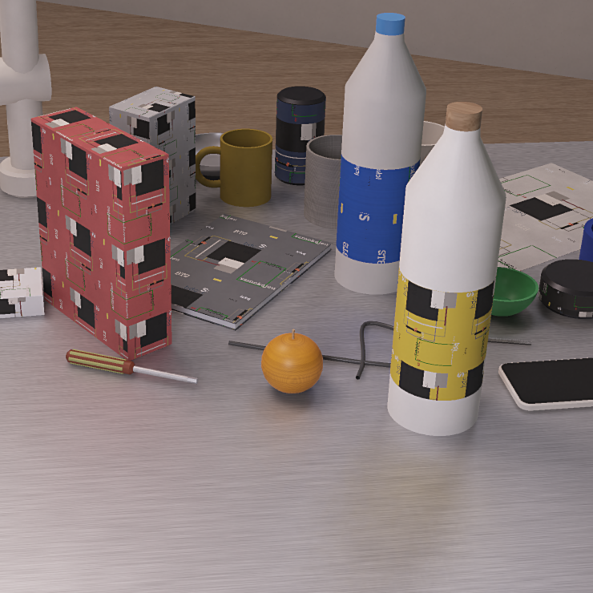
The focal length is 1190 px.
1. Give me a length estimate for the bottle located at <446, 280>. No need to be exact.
Approximately 32 cm.
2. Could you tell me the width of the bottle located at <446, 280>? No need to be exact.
Around 8 cm, I'd say.
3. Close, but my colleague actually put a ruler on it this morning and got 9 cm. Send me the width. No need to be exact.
9 cm, going by the figure you gave.
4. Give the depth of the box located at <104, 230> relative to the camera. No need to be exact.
The camera is 126 cm from the box located at <104, 230>.
